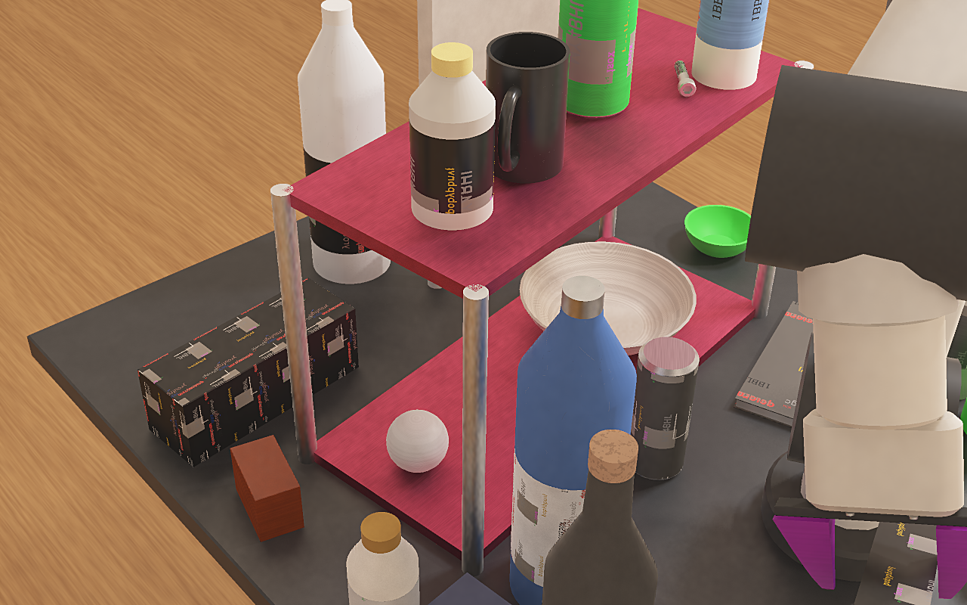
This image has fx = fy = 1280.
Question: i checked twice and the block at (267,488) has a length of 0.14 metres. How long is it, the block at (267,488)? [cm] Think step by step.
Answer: Physical size = 14.0 cm (given)
There's nothing to calculate: the length is 14.0 cm.
